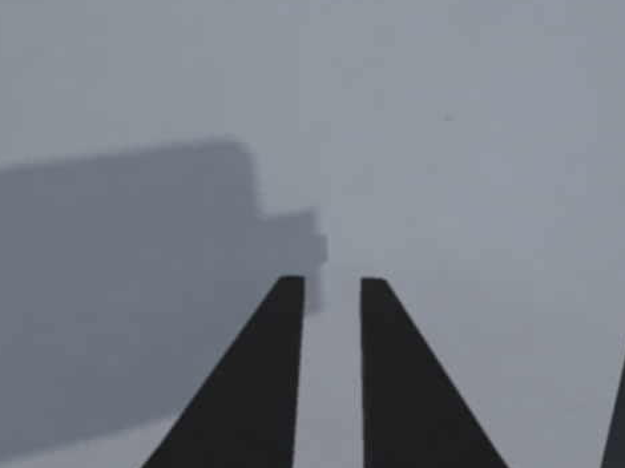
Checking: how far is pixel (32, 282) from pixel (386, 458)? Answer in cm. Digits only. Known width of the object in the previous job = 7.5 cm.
6.2

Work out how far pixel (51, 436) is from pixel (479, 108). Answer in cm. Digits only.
9.7

